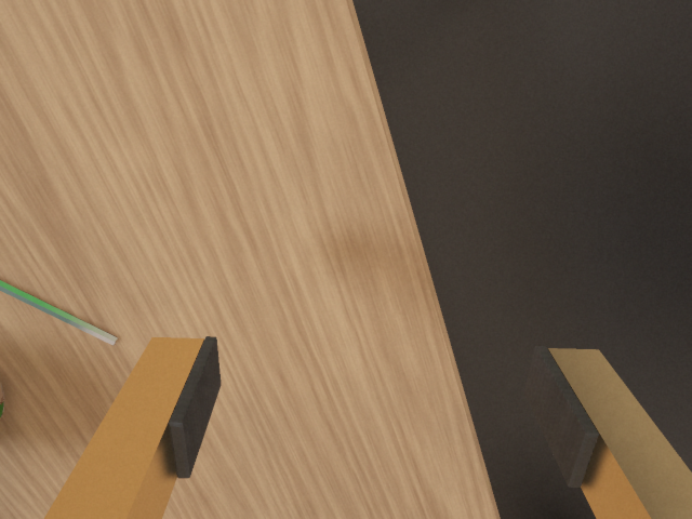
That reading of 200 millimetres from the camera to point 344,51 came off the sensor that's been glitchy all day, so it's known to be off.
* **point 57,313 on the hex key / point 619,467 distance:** 190 millimetres
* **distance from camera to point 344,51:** 161 millimetres
